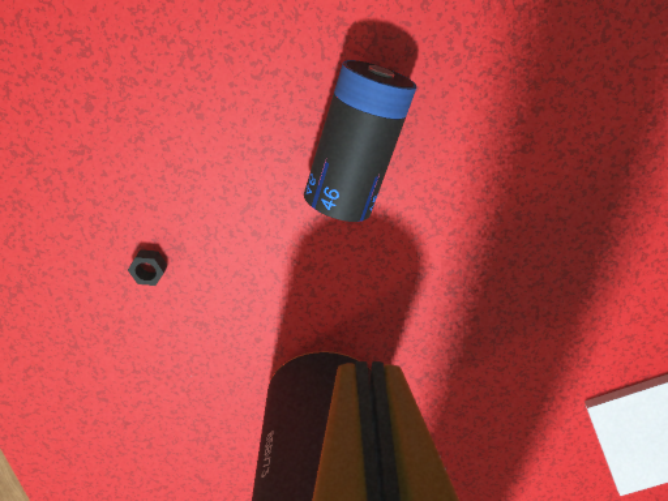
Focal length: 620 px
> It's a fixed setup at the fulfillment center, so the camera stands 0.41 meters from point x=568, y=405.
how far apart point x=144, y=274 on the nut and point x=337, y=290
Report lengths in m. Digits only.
0.113
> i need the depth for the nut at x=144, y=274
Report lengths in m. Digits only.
0.357
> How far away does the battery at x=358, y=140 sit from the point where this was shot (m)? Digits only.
0.283
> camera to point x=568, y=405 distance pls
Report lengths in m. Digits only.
0.41
